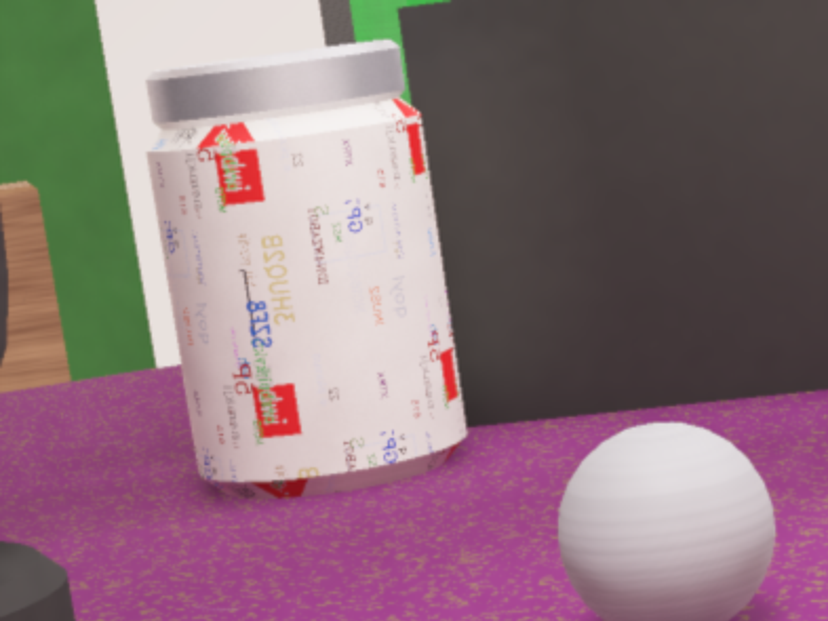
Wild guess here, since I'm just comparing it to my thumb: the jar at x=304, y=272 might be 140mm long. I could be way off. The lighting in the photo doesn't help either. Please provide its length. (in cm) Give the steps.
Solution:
Distance ≈ 69.5 cm
Endpoints: (271, 55), (335, 491)
Size in pixels = √((335 - 271)² + (491 - 55)²) = 441 px
Focal length ≈ 2750 px
True size = distance × size in pixels / focal length = 69.5 × 441 / 2750 = 11.1 cm
